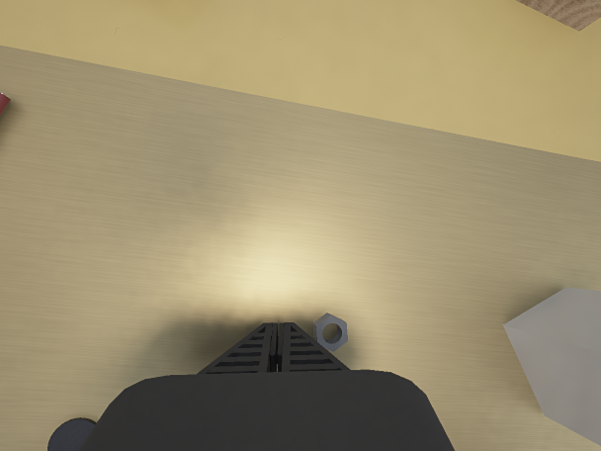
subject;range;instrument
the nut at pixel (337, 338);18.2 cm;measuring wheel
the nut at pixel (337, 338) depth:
18.2 cm
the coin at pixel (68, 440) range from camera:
16.1 cm
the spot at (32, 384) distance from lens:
16.2 cm
